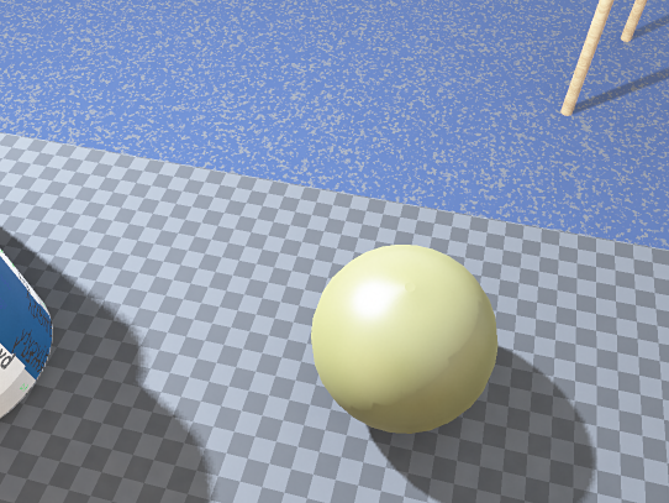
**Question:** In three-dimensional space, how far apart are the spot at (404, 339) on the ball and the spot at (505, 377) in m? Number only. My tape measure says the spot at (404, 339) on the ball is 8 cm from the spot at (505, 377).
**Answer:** 0.08

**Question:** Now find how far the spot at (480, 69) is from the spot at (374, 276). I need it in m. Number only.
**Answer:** 1.532

